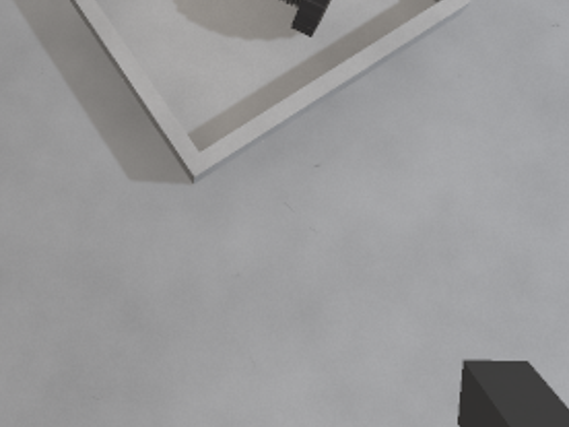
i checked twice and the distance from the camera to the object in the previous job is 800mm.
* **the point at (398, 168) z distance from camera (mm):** 299
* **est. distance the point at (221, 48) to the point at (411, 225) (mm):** 93
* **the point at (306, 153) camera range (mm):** 296
